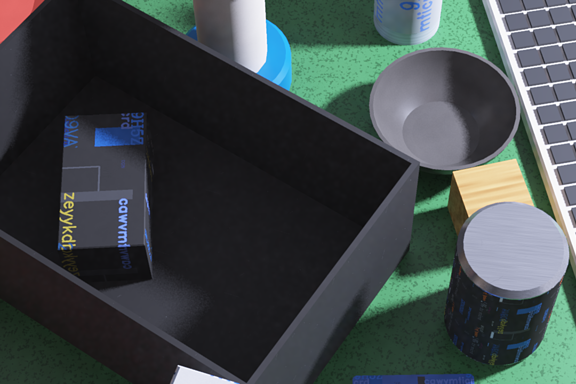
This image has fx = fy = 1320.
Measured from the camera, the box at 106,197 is 95 cm away.
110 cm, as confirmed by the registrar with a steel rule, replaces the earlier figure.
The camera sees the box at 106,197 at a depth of 110 cm.
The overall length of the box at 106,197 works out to 15 cm.
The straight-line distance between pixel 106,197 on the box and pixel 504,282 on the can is 34 cm.
